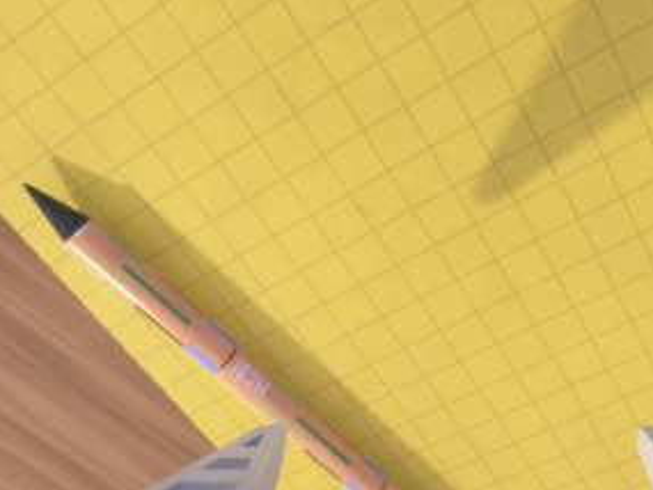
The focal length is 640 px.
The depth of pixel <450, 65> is 13.4 cm.
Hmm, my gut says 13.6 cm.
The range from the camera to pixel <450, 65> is 13.4 cm.
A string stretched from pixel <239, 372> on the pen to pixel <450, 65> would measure 8.9 cm.
